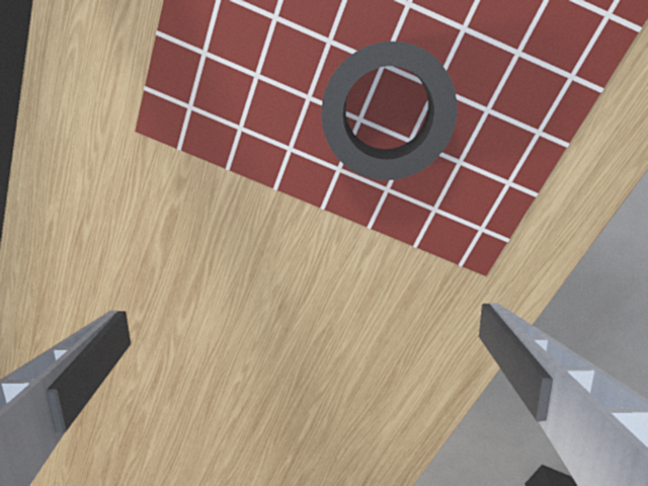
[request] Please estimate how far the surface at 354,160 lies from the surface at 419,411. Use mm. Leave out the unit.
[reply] 337
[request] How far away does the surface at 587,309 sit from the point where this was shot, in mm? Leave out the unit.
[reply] 1445
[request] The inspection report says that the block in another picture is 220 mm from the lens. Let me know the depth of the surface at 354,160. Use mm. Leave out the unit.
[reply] 401
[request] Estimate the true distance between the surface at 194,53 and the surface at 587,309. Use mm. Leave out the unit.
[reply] 1449
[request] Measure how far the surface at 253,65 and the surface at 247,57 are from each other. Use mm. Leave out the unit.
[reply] 9
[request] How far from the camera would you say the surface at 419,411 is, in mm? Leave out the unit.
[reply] 564
